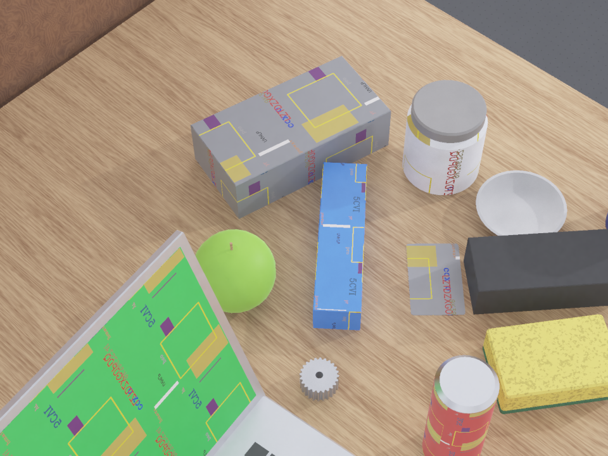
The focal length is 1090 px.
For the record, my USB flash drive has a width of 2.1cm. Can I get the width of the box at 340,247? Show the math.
Distance from the camera: about 108.4 cm
Opposite edges: (317, 244), (363, 247)
Size in the image = sqrt((363 - 317)^2 + (247 - 244)^2) = 46 px
Physical size = distance from the camera * size in the image / focal length = 108.4 * 46 / 1090 = 4.6 cm
